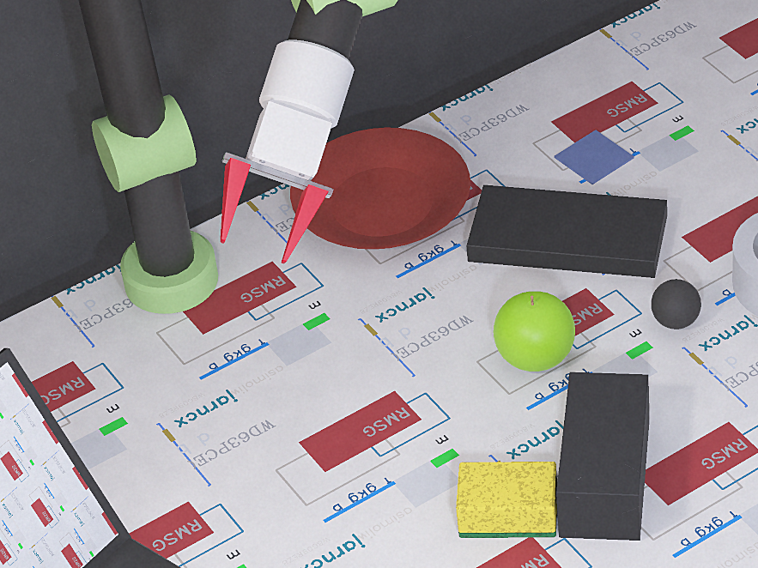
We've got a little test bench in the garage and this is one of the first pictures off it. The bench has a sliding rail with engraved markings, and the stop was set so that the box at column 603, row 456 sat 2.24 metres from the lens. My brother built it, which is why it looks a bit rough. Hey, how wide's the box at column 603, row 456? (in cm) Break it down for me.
Depth ≈ 224.0 cm (your figure)
Opposite edges: (561, 452), (646, 459)
Apparent size = √((646 − 561)² + (459 − 452)²) = 85 px
Focal length ≈ 2580 px
Real size = depth × apparent size ÷ focal length = 224.0 × 85 ÷ 2580 = 7.4 cm
